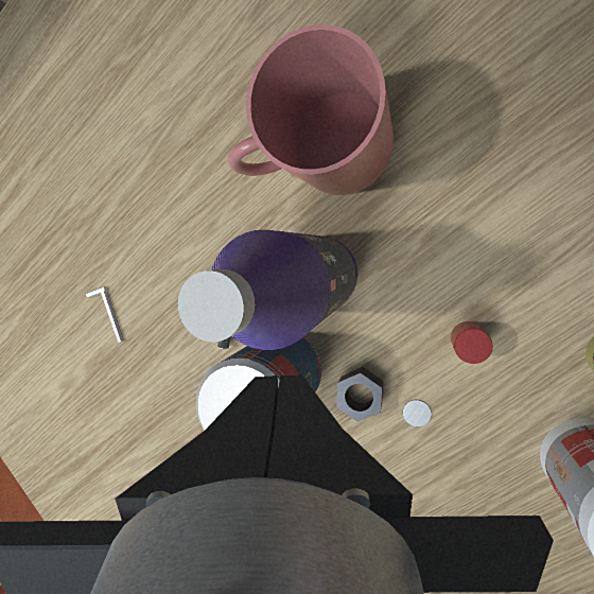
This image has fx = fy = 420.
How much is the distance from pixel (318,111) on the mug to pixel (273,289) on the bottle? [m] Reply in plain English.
In the real scene, pixel (318,111) on the mug and pixel (273,289) on the bottle are separated by 0.228 meters, point to point.
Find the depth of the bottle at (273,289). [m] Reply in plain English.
Along the camera's viewing axis, the bottle at (273,289) is 0.202 meters out.
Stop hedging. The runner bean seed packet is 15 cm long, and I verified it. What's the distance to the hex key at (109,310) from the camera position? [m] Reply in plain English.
The depth at the hex key at (109,310) is 0.444 meters.
